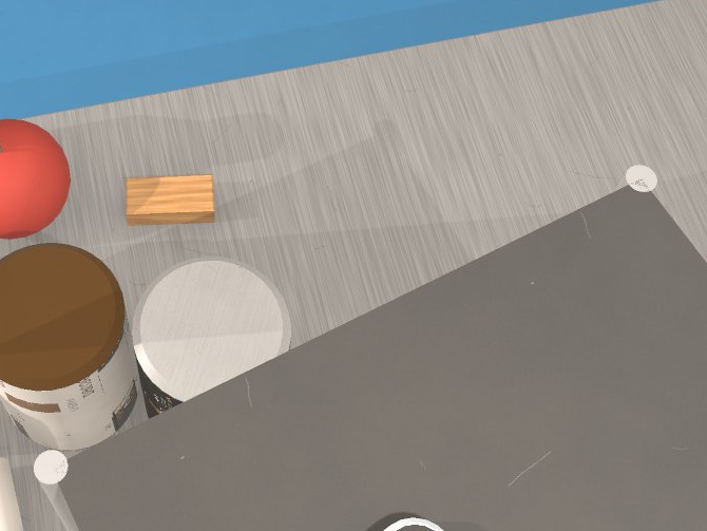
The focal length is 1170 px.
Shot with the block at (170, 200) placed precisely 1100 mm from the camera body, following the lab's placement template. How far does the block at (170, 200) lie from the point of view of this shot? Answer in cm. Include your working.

Distance ~ 110.0 cm (your figure)
There's nothing to calculate: the depth is 110.0 cm.
